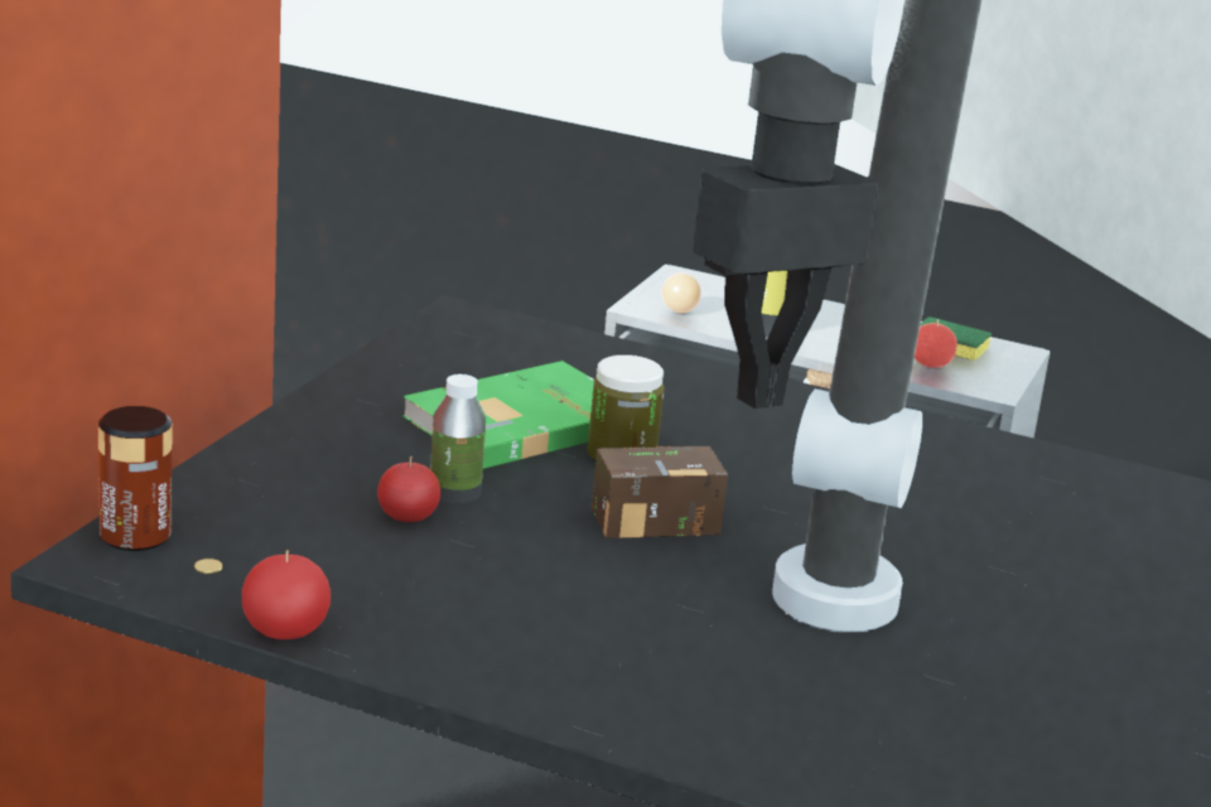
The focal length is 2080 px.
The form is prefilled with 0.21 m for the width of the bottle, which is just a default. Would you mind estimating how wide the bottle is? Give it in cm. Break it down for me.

Depth ~ 205.3 cm
Opposite edges: (433, 437), (483, 440)
Span in pixels = sqrt((483 - 433)**2 + (440 - 437)**2) = 50 px
Actual span = depth * span in pixels / focal length = 205.3 * 50 / 2080 = 4.9 cm
